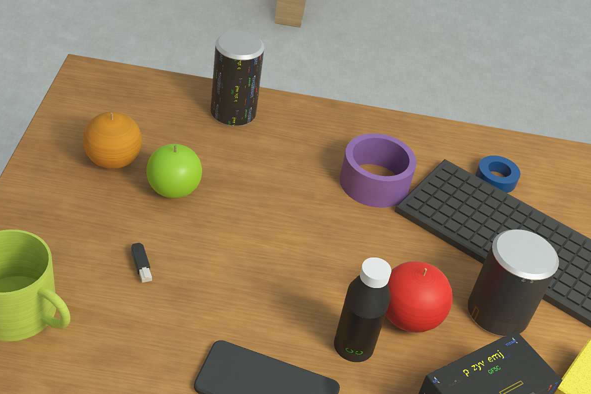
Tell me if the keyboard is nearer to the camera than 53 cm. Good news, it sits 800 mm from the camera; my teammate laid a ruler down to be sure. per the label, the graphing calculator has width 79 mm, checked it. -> Nope
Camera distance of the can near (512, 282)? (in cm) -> 65.9
